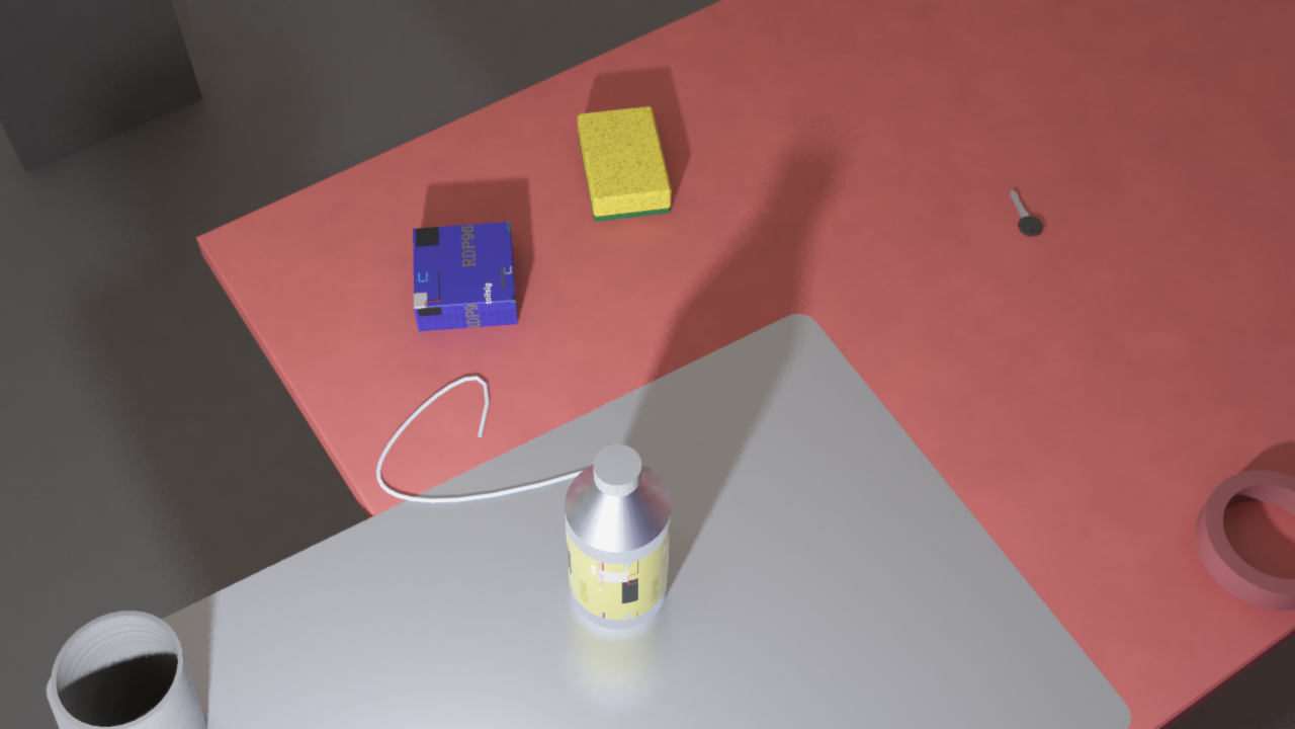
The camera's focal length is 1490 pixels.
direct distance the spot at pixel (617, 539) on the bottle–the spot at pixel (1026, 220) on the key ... 20.2 inches
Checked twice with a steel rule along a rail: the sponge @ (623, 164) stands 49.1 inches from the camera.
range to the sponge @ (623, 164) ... 49.1 inches
